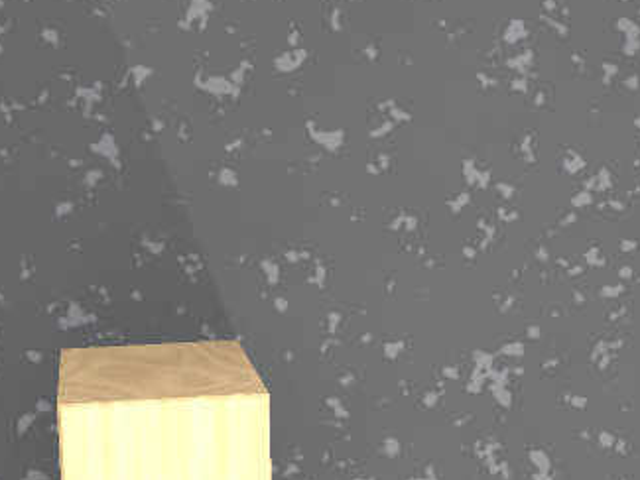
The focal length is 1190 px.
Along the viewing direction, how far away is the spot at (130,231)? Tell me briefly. It's 230 millimetres away.
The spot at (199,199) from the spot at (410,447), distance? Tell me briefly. Approximately 68 millimetres.
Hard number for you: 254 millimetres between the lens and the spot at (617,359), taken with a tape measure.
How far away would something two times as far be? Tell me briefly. Going by the figure you gave, it's 508 millimetres.
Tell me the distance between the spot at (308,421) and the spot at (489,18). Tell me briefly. I get 87 millimetres.
